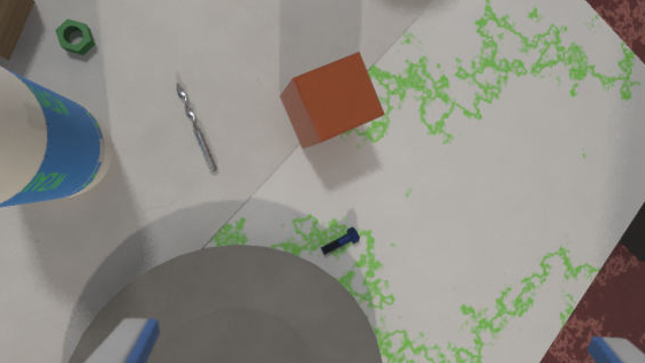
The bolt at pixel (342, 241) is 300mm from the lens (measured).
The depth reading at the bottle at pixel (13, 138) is 146mm.
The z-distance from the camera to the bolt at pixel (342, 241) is 300mm.
